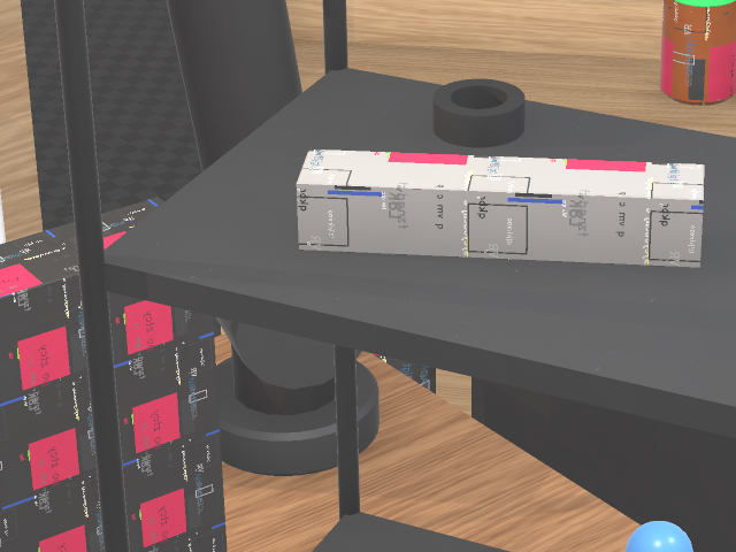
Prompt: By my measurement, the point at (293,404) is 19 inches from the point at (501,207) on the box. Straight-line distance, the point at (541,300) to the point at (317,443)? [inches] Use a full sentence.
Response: The direct distance between the point at (541,300) and the point at (317,443) works out to 19.3 inches.

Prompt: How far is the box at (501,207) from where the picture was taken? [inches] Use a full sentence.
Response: In camera coordinates, the box at (501,207) has a depth of 45.8 inches.

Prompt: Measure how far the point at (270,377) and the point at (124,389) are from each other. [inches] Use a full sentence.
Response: From the point at (270,377) to the point at (124,389) it is 10.2 inches.

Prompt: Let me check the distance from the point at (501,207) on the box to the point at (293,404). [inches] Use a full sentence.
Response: The segment joining the point at (501,207) on the box and the point at (293,404) has a length of 19 inches.

